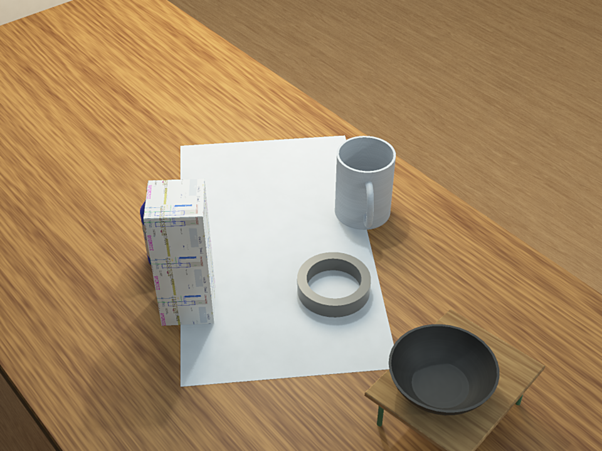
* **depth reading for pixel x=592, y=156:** 246.9 centimetres.
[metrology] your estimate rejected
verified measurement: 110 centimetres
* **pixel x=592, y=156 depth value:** 110 centimetres.
